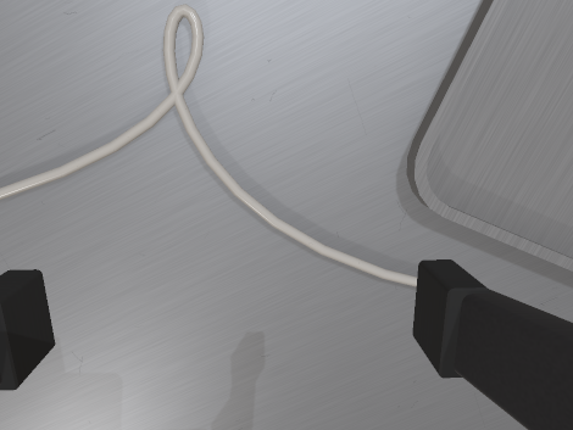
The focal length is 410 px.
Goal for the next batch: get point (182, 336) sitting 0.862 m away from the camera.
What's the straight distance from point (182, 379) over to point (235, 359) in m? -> 0.038
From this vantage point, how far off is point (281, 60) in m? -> 0.217
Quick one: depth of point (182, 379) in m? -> 0.264
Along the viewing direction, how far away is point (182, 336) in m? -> 0.256
